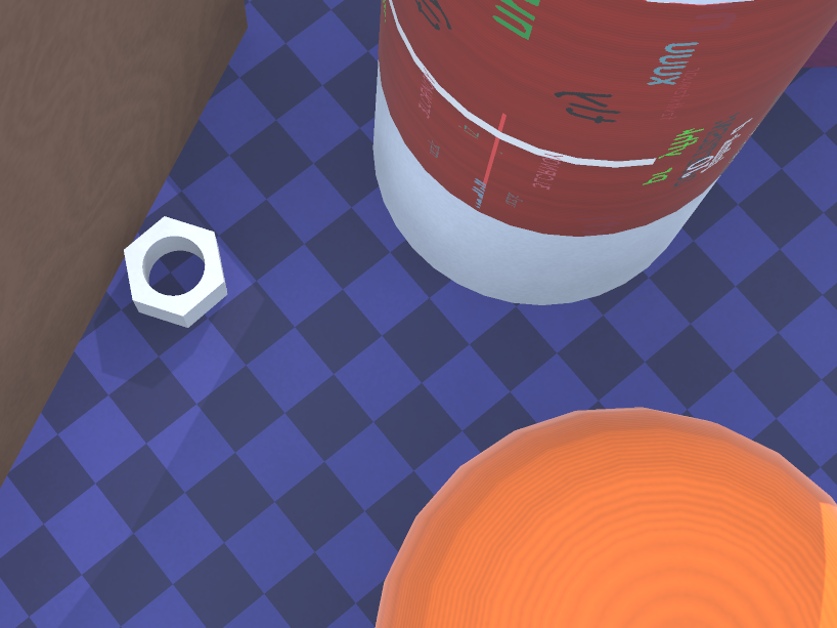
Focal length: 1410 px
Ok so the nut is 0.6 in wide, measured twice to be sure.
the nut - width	0.6 in.
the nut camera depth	9.3 in.
